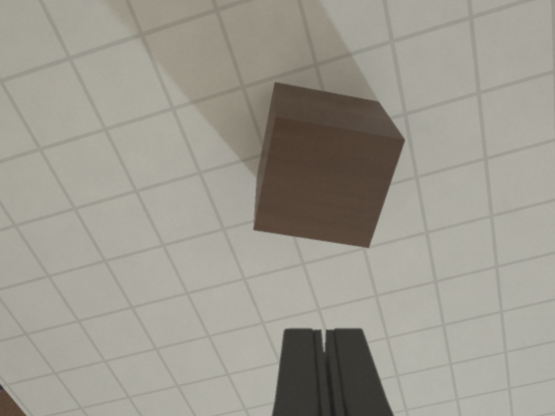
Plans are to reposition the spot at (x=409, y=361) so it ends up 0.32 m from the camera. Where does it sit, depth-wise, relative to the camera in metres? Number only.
0.283
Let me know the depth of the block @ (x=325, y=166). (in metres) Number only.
0.171
